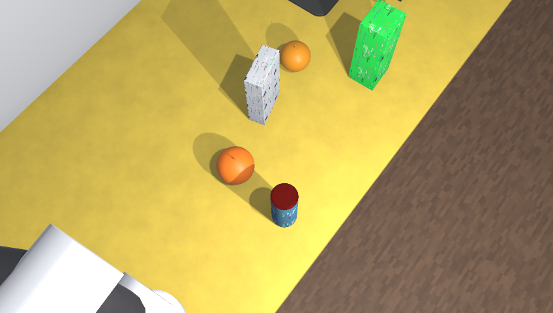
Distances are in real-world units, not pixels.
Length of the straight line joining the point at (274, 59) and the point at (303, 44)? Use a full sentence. A straight line from the point at (274, 59) to the point at (303, 44) would be 17.1 cm long.
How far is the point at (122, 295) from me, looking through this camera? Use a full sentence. The range from the camera to the point at (122, 295) is 74.2 cm.
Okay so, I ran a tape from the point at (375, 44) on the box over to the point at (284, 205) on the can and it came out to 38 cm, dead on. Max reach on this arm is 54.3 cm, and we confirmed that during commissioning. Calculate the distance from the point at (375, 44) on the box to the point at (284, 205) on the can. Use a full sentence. Measured point to point, the point at (375, 44) on the box and the point at (284, 205) on the can are 38 cm apart.
